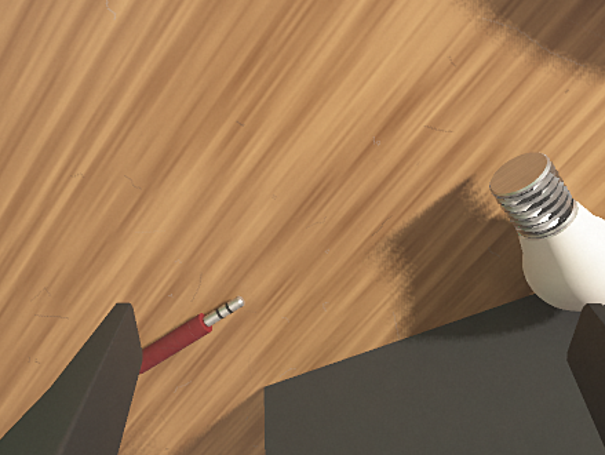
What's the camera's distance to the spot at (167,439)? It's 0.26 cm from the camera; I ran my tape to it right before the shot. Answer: 0.26 cm can't be right. It looks like about 20.5 cm.
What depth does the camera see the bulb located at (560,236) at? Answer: That's 15.1 cm.
